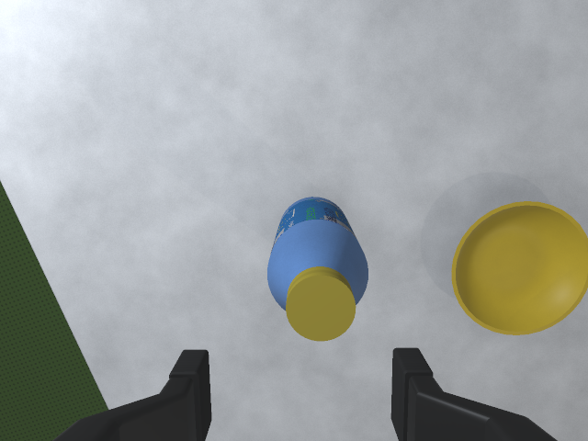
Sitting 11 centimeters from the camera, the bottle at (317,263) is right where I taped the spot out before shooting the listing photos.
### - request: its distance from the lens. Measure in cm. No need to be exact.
Along the camera's viewing axis, the bottle at (317,263) is 11 centimeters out.

